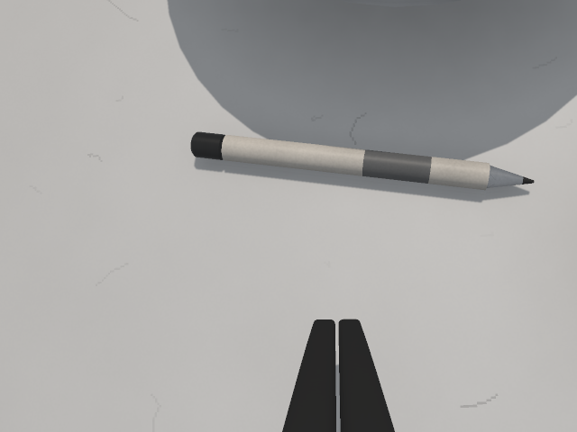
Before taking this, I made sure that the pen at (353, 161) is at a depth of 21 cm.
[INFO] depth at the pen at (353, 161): 21 cm
